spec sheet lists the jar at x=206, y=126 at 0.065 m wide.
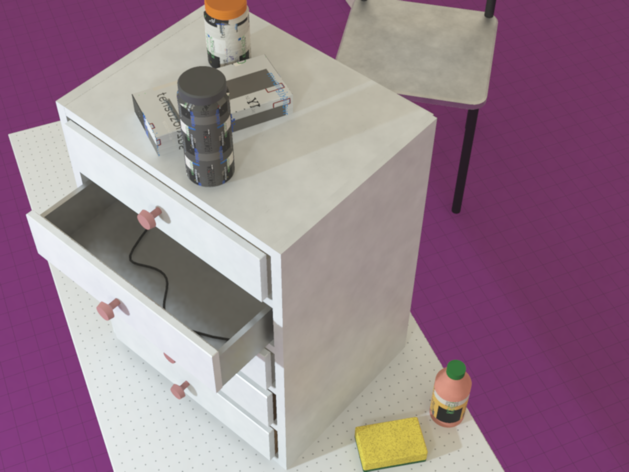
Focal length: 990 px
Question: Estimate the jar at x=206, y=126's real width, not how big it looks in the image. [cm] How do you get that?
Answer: Actual span = 6.5 cm (as stated)
So the width is 6.5 cm.
